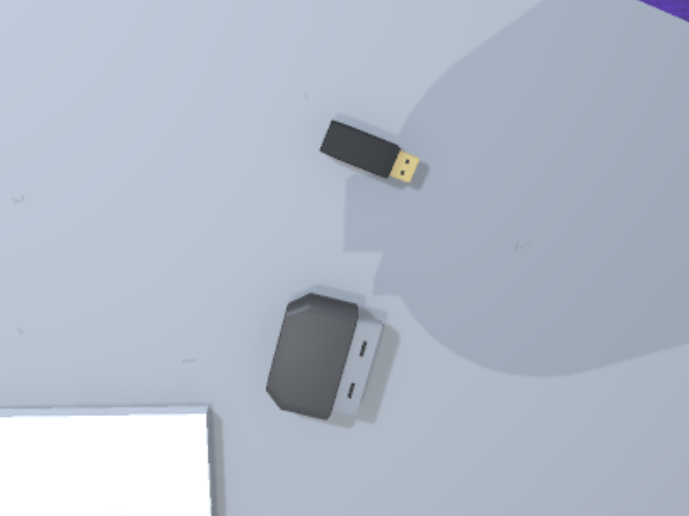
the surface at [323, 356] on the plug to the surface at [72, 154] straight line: 10 centimetres
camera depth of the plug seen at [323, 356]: 25 centimetres
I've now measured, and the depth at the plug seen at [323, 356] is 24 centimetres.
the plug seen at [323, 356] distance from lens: 24 centimetres
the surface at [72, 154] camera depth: 23 centimetres
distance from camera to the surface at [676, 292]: 25 centimetres
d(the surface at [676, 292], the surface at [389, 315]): 9 centimetres
